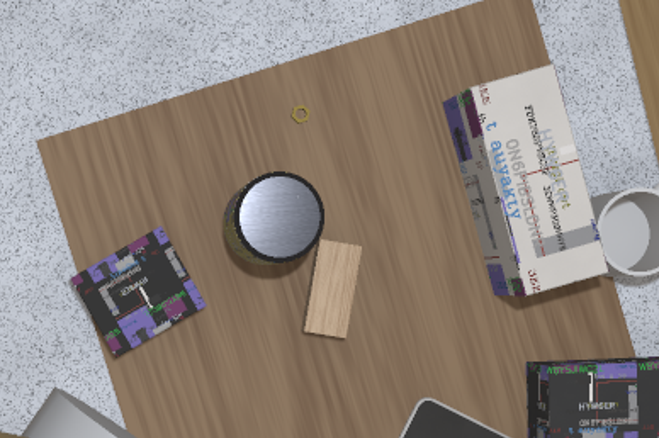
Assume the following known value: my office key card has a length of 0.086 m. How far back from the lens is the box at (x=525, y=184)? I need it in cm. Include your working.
True span ≈ 15.6 cm
Edge pixels: (497, 80), (552, 287)
Span in pixels = √((552 − 497)² + (287 − 80)²) = 214 px
Focal length ≈ 1760 px
Depth = focal length × true span / span in pixels = 1760 × 15.6 / 214 = 128.3 cm
